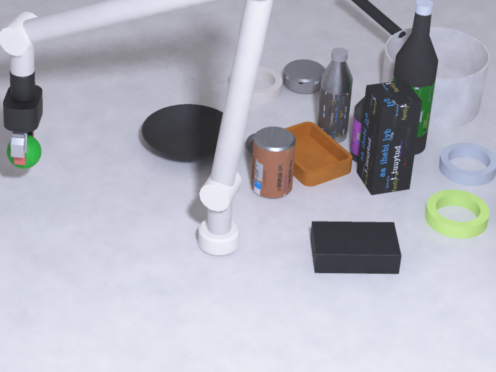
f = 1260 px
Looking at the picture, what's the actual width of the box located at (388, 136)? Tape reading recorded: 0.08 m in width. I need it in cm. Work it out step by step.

Actual size = 8.0 cm (given)
No estimate is needed, so the answer is 8.0 cm.
